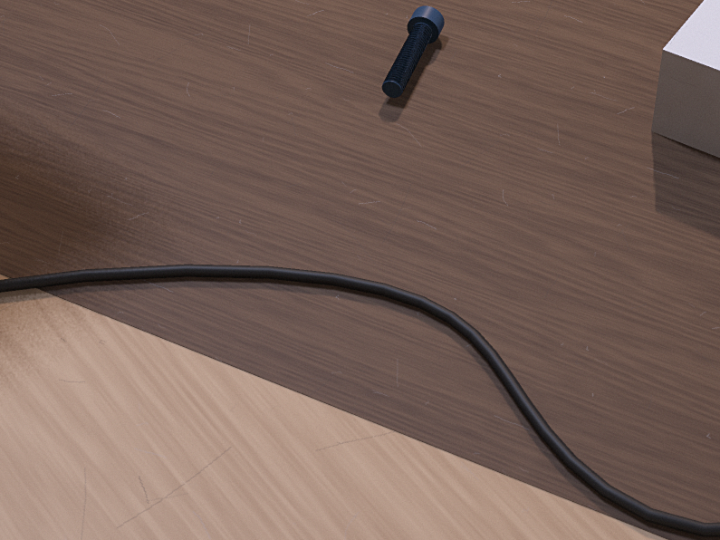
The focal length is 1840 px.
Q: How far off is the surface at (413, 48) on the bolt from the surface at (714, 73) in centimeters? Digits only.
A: 14.1
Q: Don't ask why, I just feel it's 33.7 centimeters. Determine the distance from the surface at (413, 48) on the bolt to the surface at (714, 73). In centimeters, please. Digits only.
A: 14.1
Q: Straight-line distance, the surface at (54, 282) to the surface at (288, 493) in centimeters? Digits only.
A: 14.4
